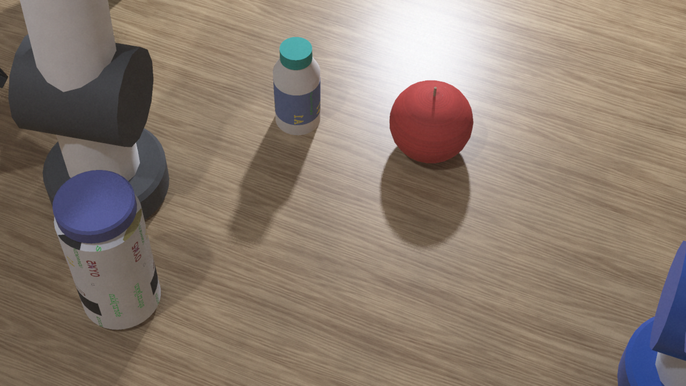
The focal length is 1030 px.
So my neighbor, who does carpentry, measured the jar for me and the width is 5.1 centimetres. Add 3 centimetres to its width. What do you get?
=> That comes to 8.1 centimetres.
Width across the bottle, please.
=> 3.4 centimetres wide.
